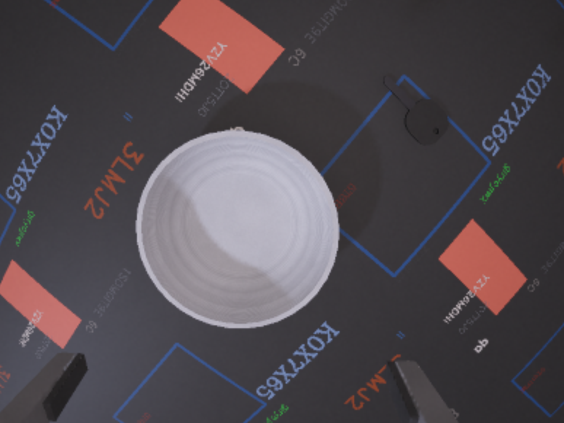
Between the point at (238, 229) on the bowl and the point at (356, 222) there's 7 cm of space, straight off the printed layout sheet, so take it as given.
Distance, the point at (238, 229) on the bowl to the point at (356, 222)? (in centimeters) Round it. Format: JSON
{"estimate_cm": 7}

